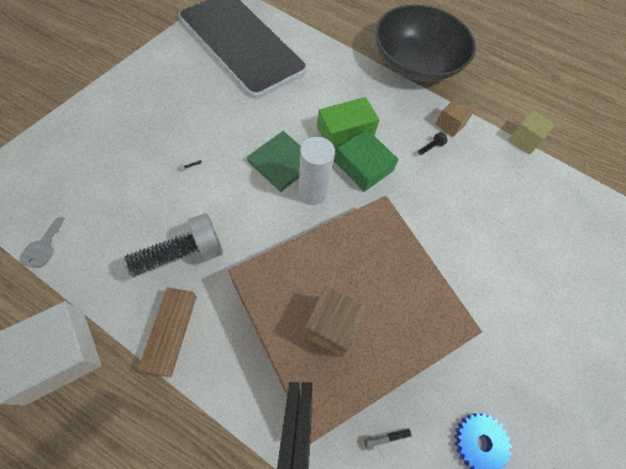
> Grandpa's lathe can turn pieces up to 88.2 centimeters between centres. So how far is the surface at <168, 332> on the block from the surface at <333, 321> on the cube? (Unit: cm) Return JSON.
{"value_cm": 13.1}
